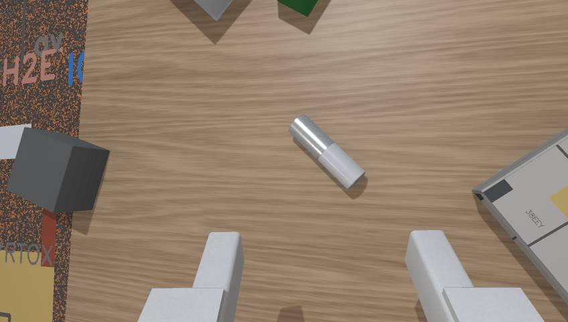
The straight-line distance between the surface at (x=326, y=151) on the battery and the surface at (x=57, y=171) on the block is 18.2 cm.
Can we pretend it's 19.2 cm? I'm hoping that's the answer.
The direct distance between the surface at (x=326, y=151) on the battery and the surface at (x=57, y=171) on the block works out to 18.2 cm.
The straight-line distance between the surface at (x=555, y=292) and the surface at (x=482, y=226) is 4.3 cm.
